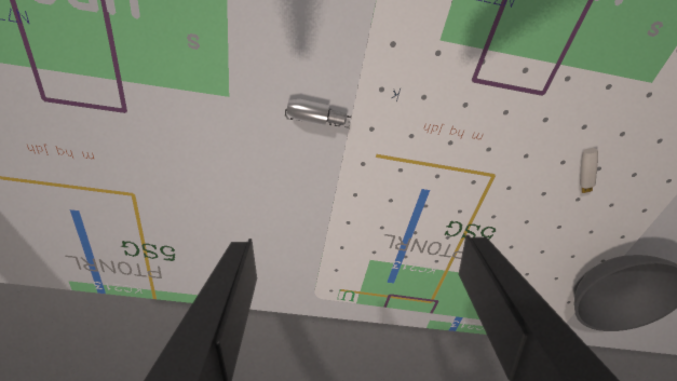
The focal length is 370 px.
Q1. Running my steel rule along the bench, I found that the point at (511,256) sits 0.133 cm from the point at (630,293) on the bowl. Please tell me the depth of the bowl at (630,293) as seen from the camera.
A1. 0.36 meters.

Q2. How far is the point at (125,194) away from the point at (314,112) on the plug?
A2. 0.186 meters.

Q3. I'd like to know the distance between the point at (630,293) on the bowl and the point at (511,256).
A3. That 0.133 cm doesn't fit this picture. I'd estimate 0.133 meters.

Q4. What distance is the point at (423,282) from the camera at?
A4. 0.366 meters.

